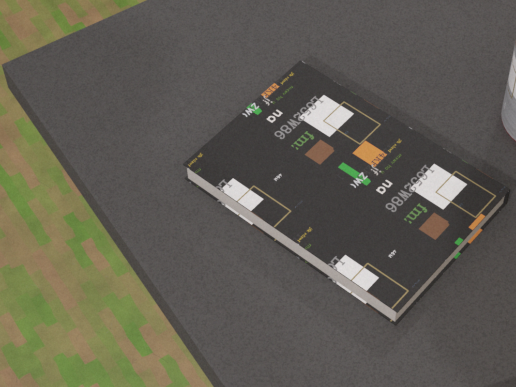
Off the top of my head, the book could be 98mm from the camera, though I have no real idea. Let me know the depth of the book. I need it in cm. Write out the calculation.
Actual span ≈ 18.4 cm
Edge pixels: (242, 111), (455, 259)
Span in pixels = √((455 − 242)² + (259 − 111)²) = 259 px
Focal length ≈ 1230 px
Distance = focal length × actual span ÷ span in pixels = 1230 × 18.4 ÷ 259 = 87.4 cm
